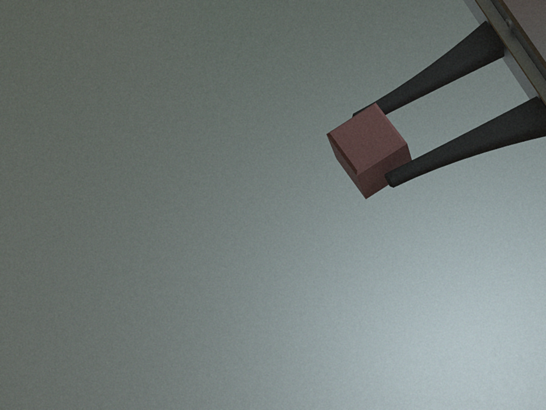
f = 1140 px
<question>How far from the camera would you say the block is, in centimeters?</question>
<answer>~46.9 cm</answer>
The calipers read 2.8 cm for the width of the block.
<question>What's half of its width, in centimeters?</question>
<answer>1.4 cm</answer>
